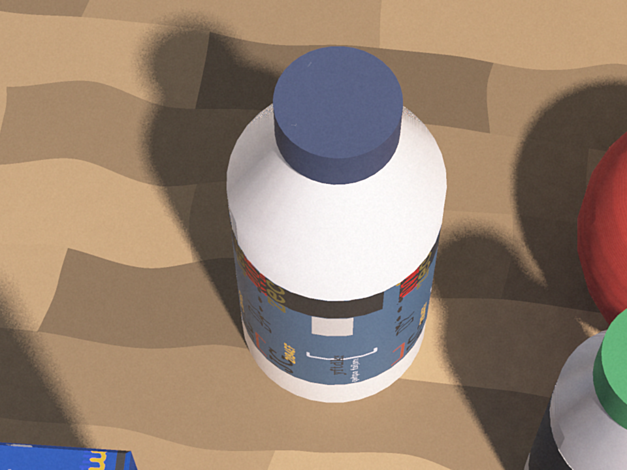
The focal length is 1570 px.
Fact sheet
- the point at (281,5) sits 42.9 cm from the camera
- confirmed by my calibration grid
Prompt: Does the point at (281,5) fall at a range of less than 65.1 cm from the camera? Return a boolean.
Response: true

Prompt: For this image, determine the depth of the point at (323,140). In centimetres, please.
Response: 29.2 cm

